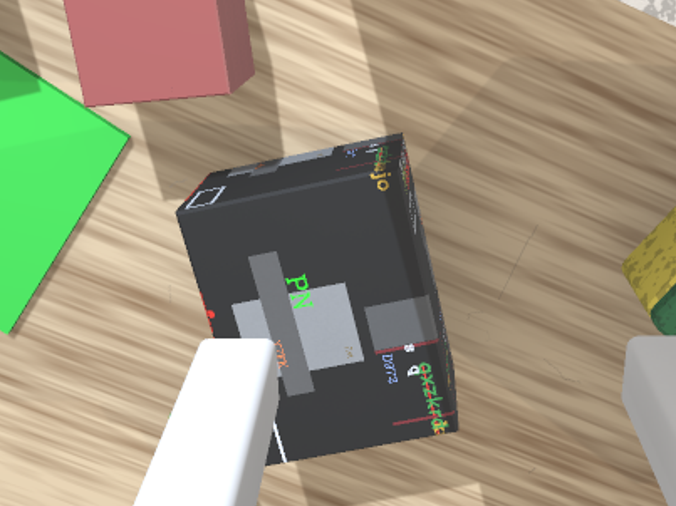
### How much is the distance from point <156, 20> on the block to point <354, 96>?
About 5.9 cm, straight-line.

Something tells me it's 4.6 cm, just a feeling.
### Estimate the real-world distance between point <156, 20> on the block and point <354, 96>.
approx 5.9 cm

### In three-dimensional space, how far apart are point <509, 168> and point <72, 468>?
It's about 16.3 cm.

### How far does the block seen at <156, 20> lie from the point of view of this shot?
I'd estimate 21 cm.

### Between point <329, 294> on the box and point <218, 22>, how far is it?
approx 6.8 cm

